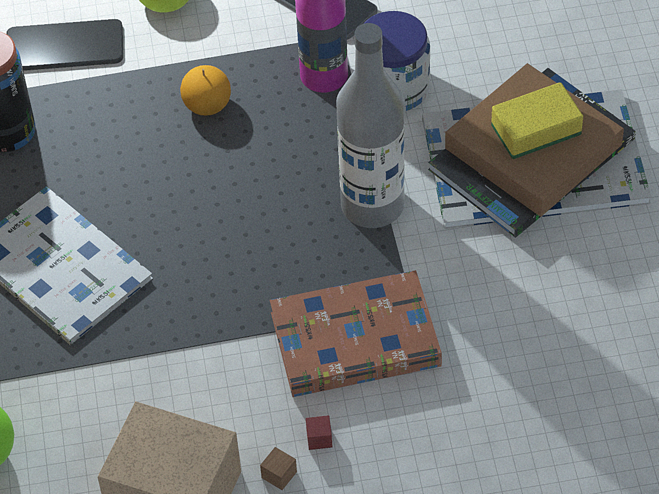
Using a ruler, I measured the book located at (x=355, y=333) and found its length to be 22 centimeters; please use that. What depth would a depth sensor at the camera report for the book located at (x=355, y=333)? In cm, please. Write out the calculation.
True size: about 22.0 cm, as given
Opposite edges: (280, 348), (430, 317)
Apparent size = sqrt((430 - 280)^2 + (348 - 317)^2) = 153 px
Focal length: about 2130 px
Distance = focal length * true size / apparent size = 2130 * 22.0 / 153 = 306.3 cm
